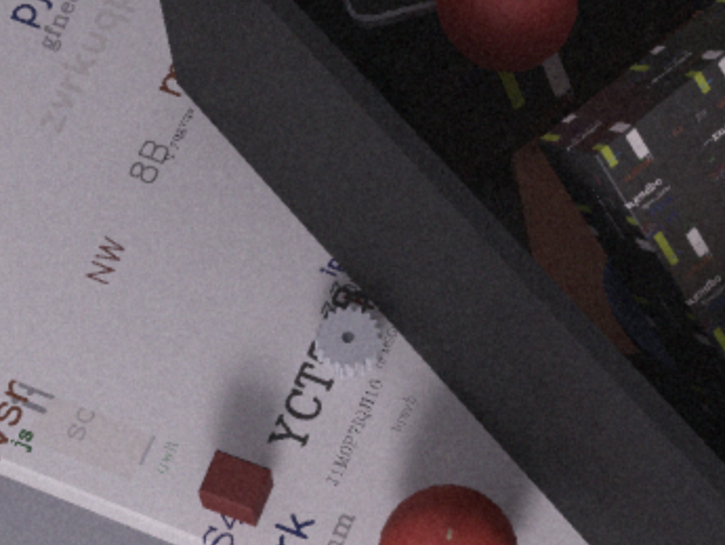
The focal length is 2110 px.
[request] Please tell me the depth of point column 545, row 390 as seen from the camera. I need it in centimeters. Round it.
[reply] Looks like 95cm.
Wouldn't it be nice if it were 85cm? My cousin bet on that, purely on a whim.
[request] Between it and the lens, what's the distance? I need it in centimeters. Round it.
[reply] Roughly 95cm from the viewpoint.
